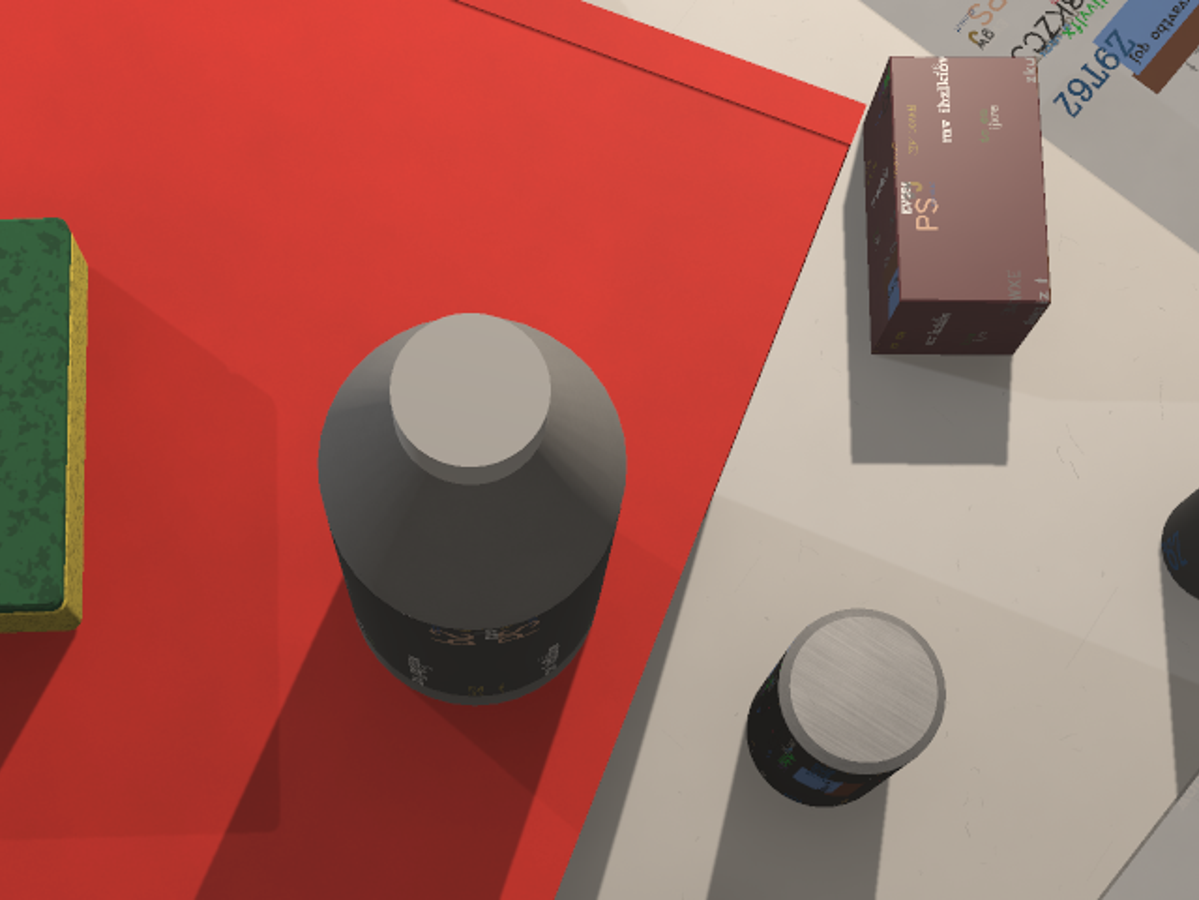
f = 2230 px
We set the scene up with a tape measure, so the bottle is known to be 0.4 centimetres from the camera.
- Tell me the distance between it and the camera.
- I think there's been a mix-up: it looks like 43.4 centimetres, not 0.4 centimetres.
